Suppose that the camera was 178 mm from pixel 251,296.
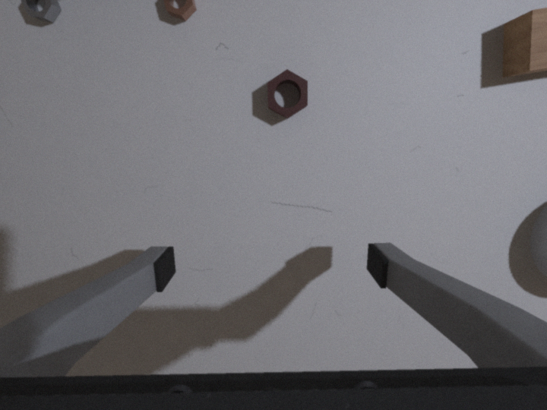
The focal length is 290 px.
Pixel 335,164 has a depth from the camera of 159 mm.
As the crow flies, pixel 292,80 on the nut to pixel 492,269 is 159 mm.
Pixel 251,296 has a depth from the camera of 178 mm.
